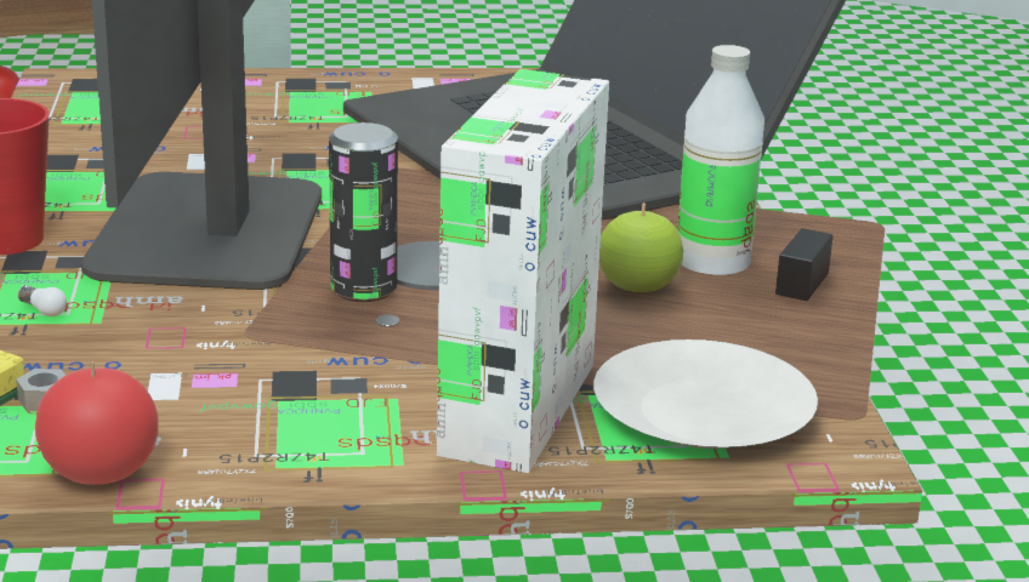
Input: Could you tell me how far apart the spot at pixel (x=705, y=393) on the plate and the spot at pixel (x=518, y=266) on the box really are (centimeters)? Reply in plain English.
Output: Around 22.9 cm.
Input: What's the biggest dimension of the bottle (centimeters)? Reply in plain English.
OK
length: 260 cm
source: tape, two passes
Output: It looks closer to 18.9 cm, so I'd double-check that 260 cm.
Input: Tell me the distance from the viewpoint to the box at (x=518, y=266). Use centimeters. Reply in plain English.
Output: It's about 113.5 cm away.
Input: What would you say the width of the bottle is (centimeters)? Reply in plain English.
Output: Roughly 6.2 cm.
